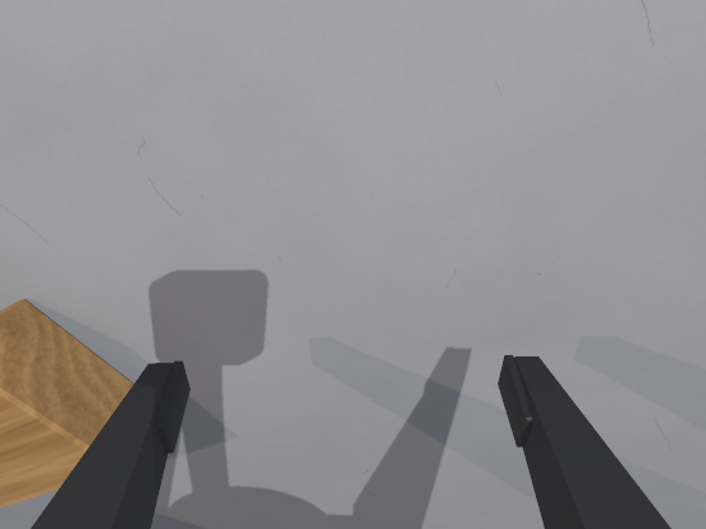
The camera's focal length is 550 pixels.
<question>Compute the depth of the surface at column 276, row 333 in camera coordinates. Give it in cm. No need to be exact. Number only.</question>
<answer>18</answer>
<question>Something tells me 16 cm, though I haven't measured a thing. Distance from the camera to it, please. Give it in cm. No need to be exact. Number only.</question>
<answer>18</answer>
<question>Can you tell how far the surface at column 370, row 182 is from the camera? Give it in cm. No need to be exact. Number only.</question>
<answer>14</answer>
